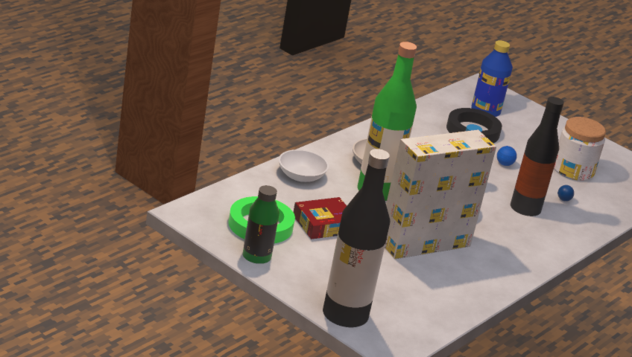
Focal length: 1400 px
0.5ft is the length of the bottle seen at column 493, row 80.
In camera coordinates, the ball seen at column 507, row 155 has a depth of 9ft.
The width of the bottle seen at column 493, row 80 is 0.2ft.
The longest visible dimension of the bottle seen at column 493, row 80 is 0.5ft.
